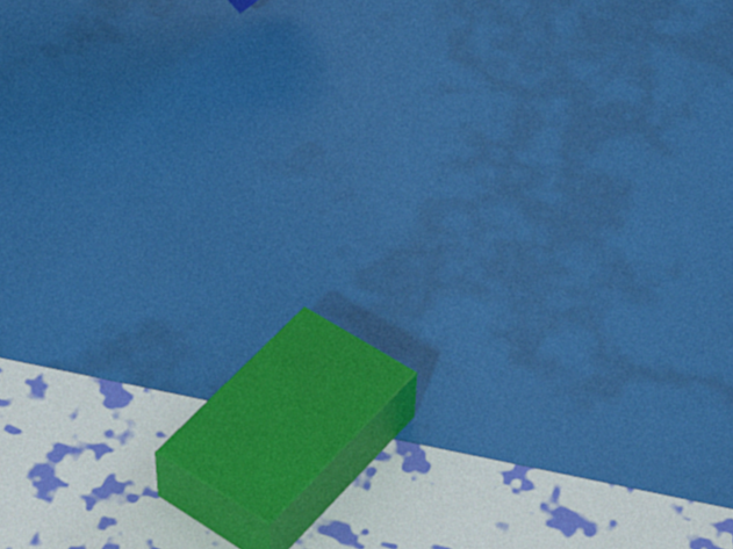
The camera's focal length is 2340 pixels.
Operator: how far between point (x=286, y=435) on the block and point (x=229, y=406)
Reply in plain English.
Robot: Around 1.6 centimeters.
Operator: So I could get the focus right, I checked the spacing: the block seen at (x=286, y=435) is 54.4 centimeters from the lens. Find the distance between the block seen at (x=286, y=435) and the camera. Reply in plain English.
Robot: That's 54.4 centimeters.
